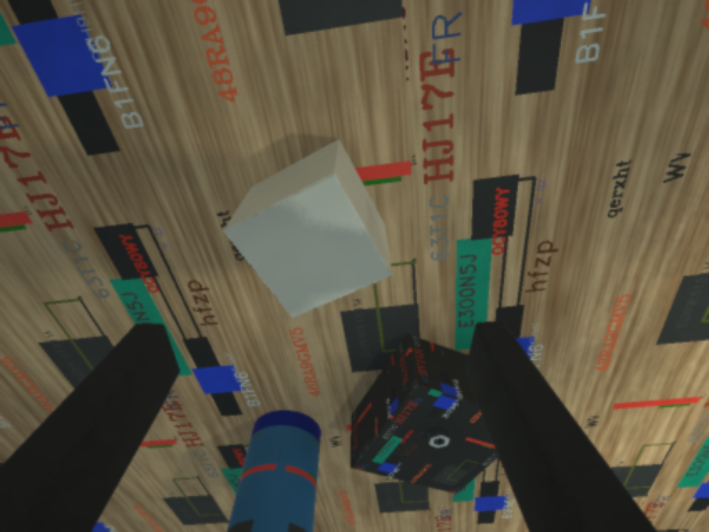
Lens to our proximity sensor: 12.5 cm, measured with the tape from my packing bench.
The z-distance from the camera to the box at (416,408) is 24.7 cm.
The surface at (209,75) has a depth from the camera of 18.5 cm.
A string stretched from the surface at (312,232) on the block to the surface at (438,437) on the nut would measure 17.4 cm.
